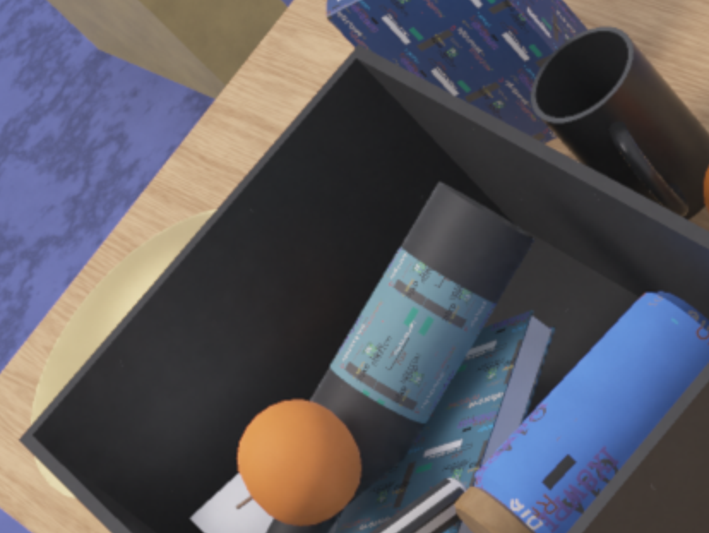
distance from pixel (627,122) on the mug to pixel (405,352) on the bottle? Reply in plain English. They're about 0.2 m apart.
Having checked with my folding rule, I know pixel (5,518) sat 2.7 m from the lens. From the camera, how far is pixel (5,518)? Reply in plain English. The answer is 2.7 m.
